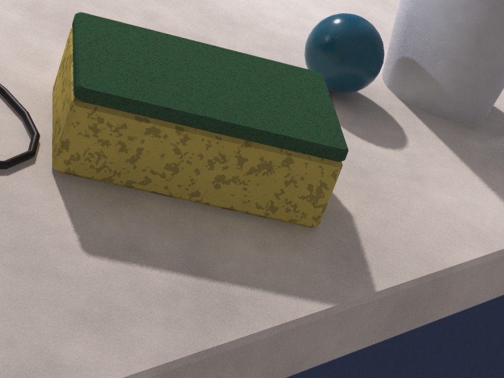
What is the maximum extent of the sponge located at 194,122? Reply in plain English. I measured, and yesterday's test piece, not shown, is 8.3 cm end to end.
Approximately 12.7 cm.
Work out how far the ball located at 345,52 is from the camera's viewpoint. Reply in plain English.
Roughly 75.4 cm.
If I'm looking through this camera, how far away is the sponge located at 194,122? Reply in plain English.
I'd estimate 61.1 cm.
